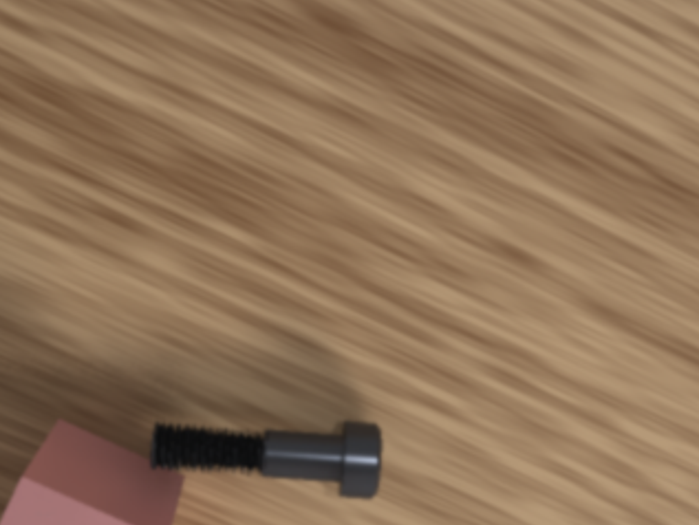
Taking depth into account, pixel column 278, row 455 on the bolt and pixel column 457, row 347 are 1.7 in apart.
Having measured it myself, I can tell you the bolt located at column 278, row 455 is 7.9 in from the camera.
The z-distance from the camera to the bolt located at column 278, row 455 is 7.9 in.
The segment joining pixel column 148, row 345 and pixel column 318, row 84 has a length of 2.5 in.
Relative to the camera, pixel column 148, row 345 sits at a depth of 8.2 in.
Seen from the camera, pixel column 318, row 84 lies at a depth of 7.8 in.
